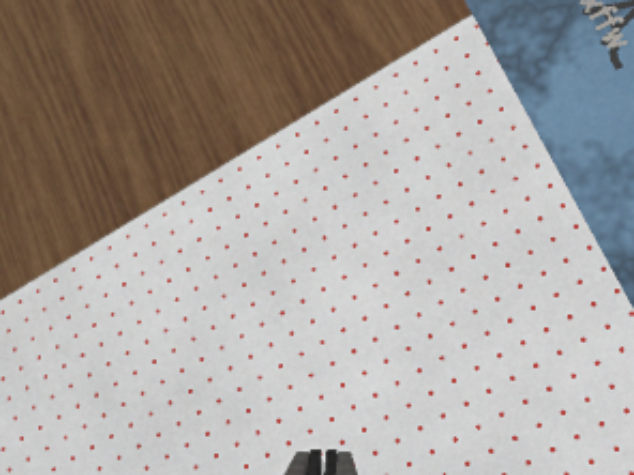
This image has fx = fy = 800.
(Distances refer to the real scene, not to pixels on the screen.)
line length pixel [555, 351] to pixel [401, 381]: 5 cm
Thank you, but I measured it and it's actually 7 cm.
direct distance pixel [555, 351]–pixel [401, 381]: 7 cm
